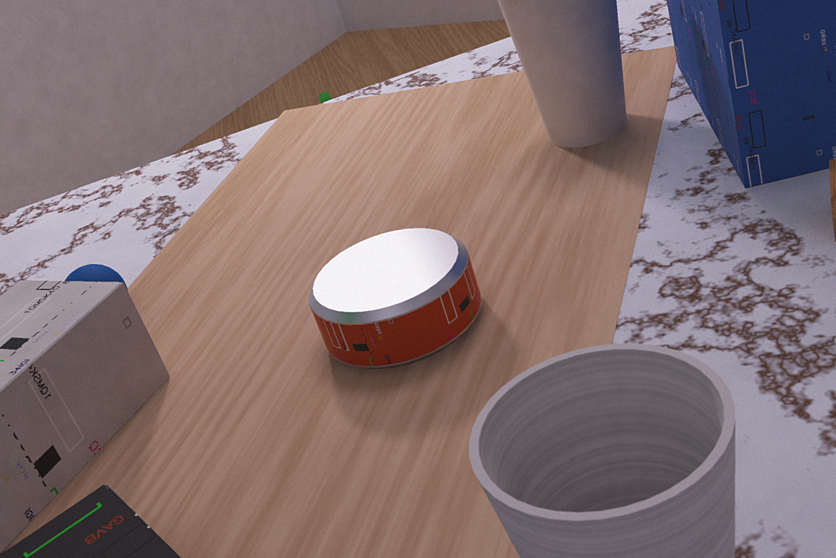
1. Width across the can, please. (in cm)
8.2
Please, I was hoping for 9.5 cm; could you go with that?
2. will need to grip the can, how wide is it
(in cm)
8.2
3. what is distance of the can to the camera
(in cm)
51.2
